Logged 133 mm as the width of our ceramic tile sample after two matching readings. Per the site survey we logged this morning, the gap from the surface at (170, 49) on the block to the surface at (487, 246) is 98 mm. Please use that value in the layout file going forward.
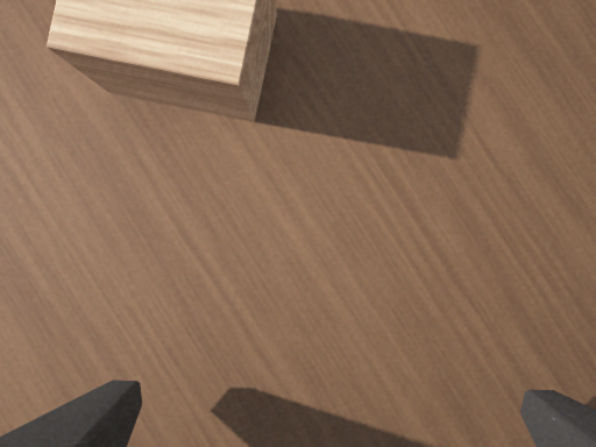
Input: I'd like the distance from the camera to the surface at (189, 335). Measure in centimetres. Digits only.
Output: 11.9
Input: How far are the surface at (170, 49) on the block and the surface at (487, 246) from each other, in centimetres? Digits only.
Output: 9.8
